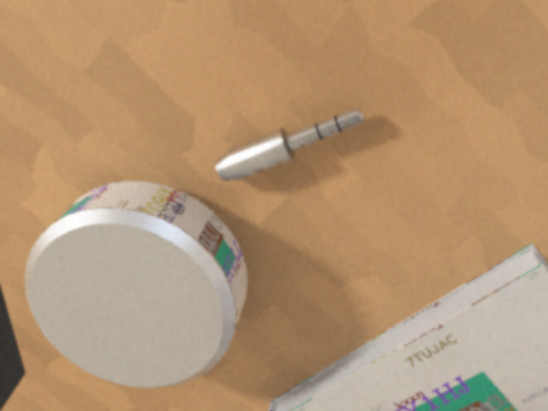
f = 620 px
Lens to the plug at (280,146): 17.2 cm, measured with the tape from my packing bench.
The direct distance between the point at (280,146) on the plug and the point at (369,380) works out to 8.2 cm.
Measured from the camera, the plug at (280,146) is 17.2 cm away.
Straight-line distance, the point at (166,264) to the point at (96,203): 2.6 cm.
